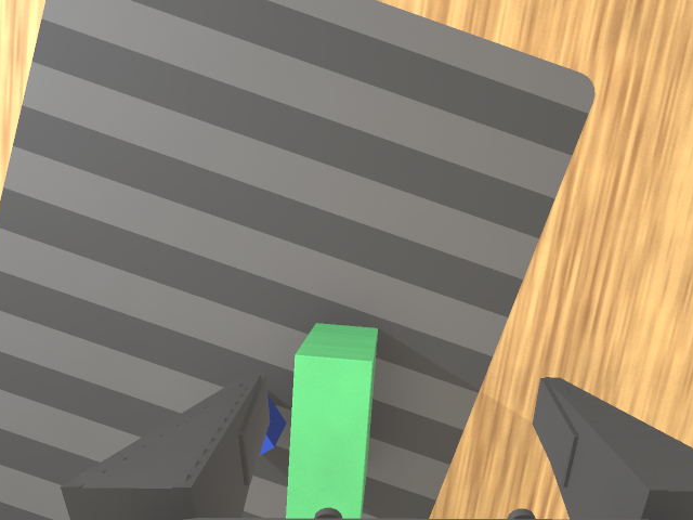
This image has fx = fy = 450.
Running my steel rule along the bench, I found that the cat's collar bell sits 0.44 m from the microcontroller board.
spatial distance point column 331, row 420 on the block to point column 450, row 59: 0.18 m
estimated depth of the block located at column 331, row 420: 0.2 m
